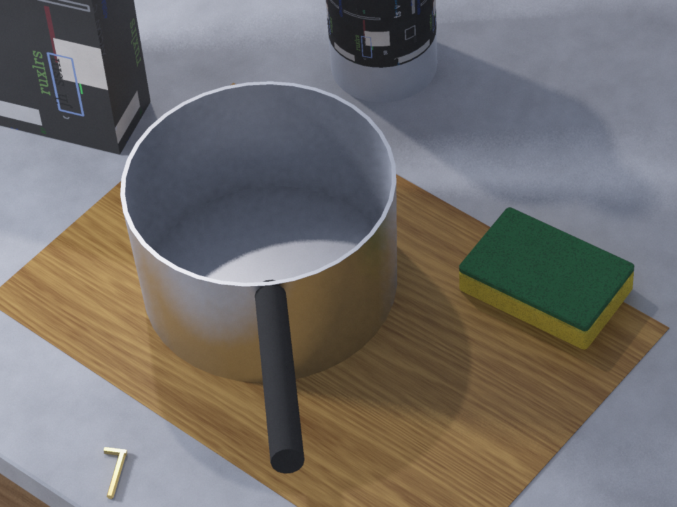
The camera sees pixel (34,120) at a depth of 183cm.
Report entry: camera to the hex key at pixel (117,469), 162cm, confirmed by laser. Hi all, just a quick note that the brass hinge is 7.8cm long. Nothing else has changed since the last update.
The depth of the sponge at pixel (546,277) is 168cm.
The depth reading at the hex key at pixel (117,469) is 162cm.
